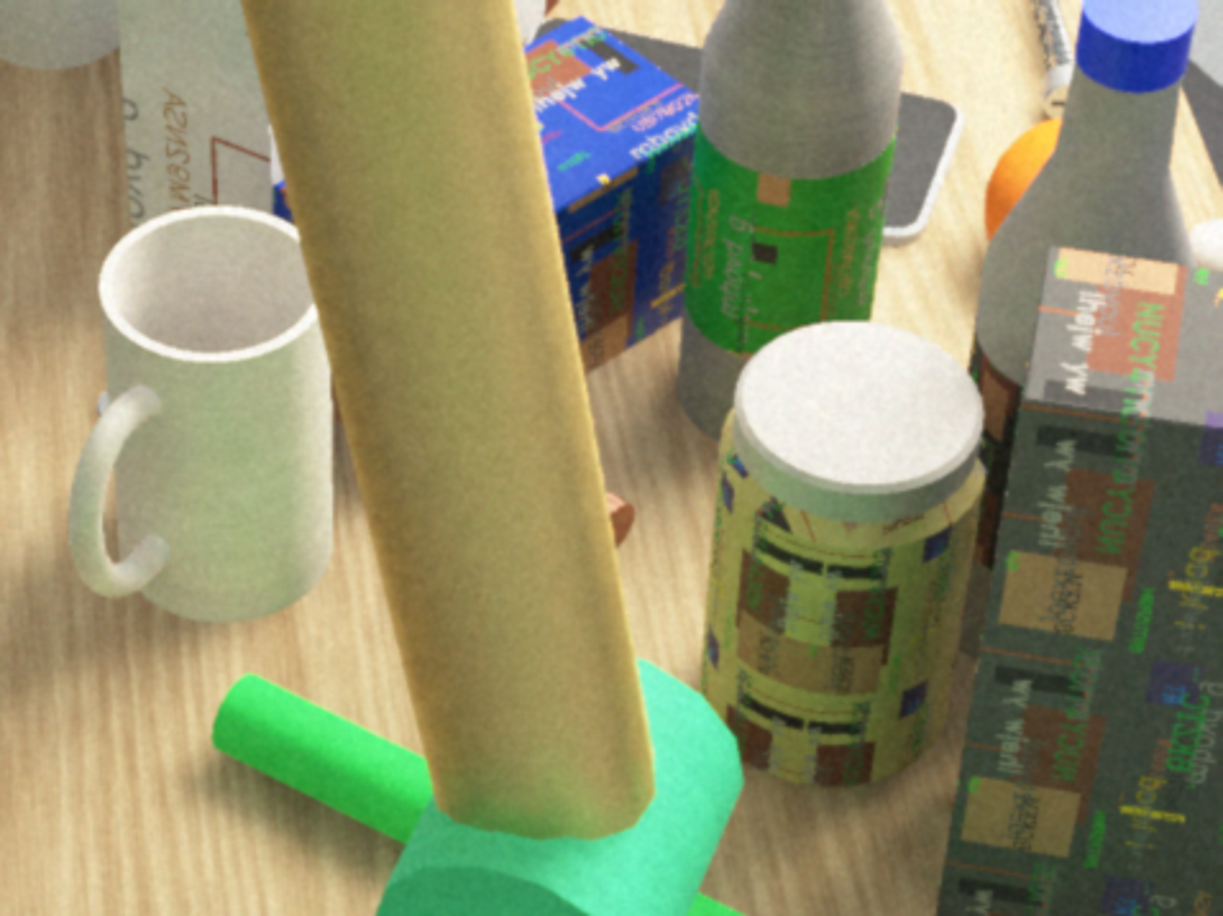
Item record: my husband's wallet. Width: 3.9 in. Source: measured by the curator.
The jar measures 2.8 in across.
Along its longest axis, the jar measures 5.4 in.
